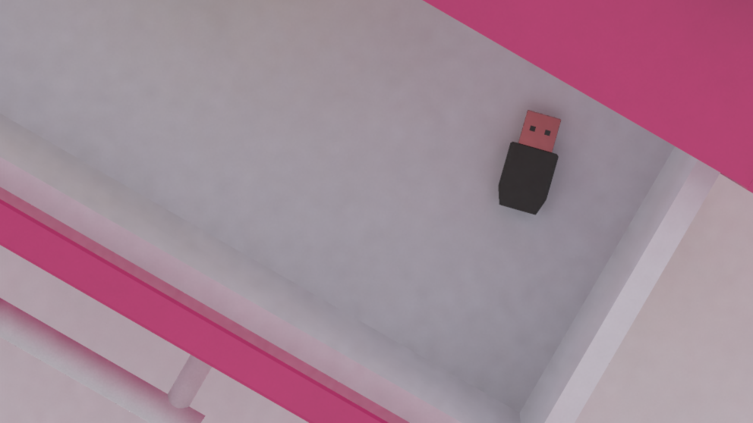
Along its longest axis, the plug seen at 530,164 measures 3 centimetres.
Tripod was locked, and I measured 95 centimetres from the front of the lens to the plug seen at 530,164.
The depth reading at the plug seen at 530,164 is 95 centimetres.
